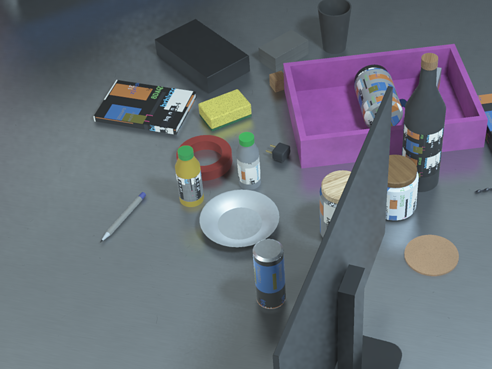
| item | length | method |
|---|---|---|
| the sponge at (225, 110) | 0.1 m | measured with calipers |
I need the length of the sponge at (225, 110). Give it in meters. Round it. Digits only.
0.1
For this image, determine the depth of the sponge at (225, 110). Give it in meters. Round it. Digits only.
2
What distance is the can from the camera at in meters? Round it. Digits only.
1.6
